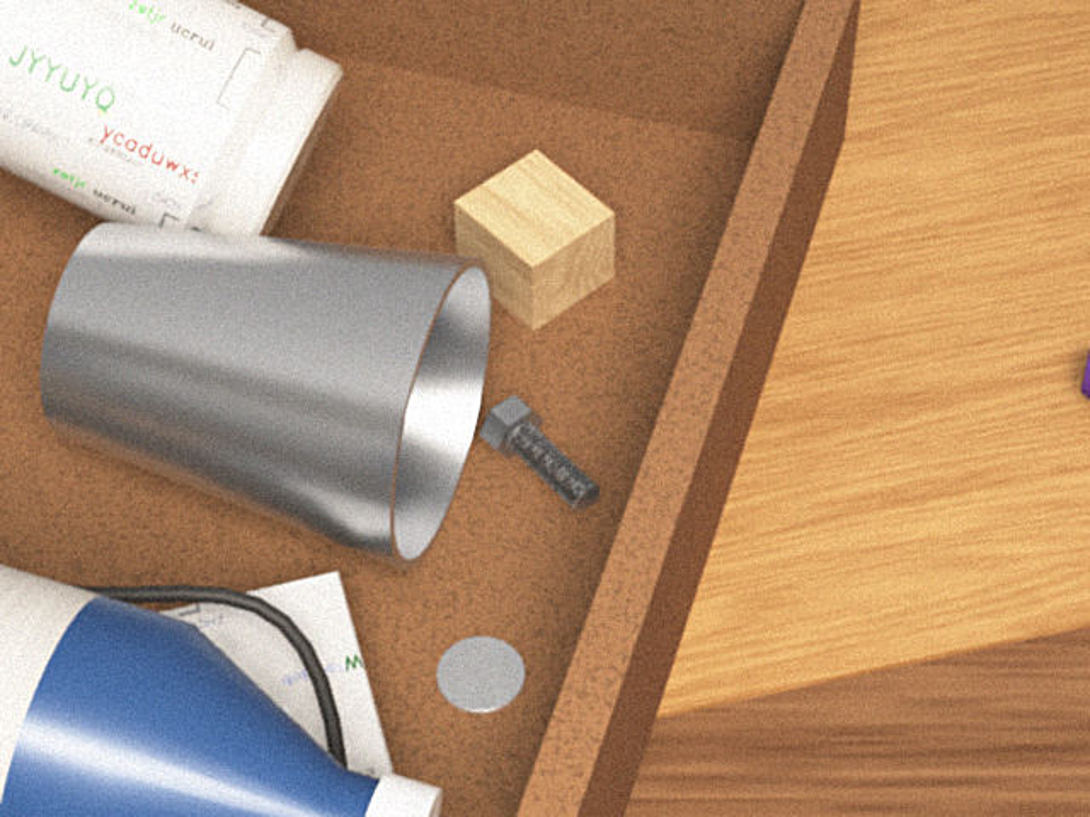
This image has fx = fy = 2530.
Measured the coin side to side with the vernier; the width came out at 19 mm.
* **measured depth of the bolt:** 585 mm
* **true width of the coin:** 19 mm
